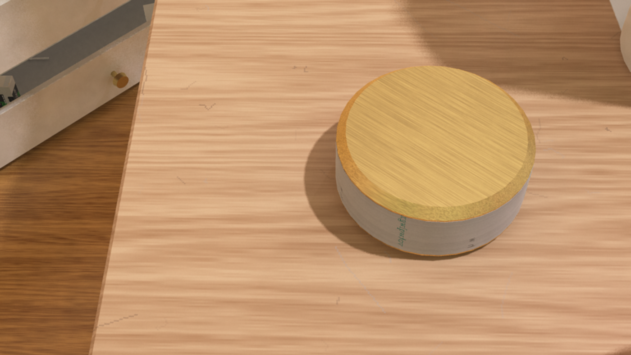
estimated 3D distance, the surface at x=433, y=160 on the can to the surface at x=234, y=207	9 centimeters
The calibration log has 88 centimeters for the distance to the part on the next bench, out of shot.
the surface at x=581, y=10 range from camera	48 centimeters
